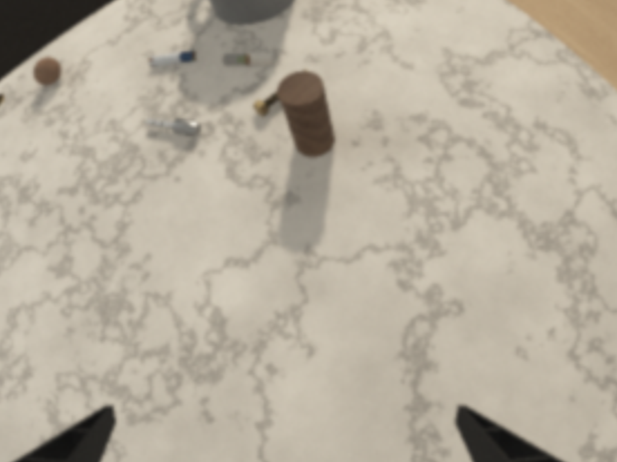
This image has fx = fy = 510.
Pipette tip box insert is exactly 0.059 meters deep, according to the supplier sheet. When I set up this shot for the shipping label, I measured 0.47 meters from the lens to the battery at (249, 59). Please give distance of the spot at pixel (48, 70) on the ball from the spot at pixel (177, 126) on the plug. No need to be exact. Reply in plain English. Between the spot at pixel (48, 70) on the ball and the spot at pixel (177, 126) on the plug, the distance is 0.21 meters.
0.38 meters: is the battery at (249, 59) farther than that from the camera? yes
